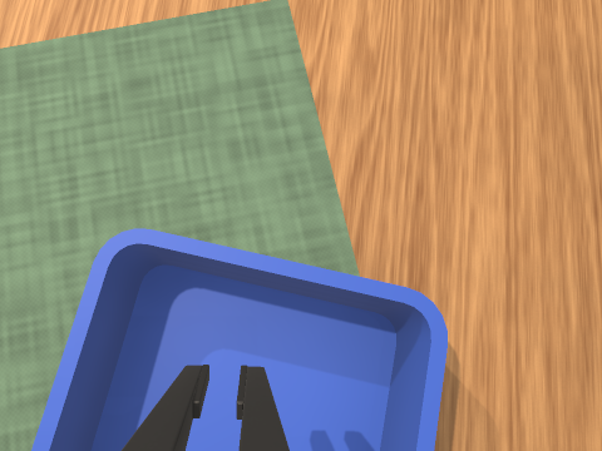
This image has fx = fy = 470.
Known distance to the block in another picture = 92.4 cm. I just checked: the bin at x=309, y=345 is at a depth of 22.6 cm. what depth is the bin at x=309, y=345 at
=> 22.6 cm.
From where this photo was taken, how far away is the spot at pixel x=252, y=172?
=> 25 cm.
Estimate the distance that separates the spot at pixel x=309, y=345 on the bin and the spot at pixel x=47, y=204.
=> 15.4 cm.
